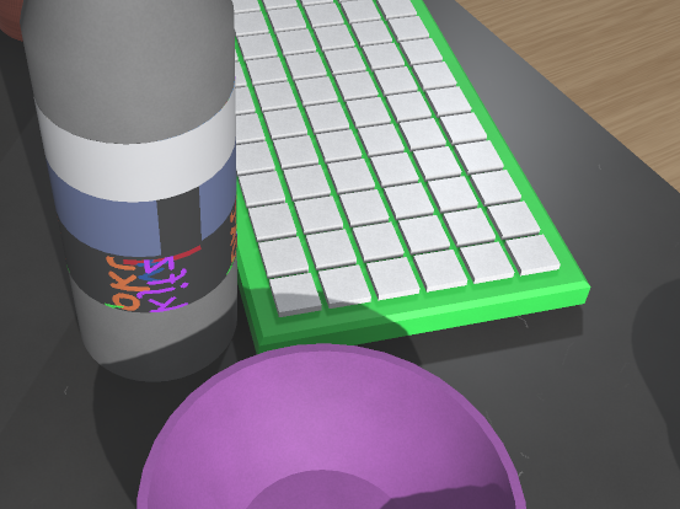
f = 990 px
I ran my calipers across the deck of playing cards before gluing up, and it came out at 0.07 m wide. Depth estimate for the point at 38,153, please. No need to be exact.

about 0.43 m

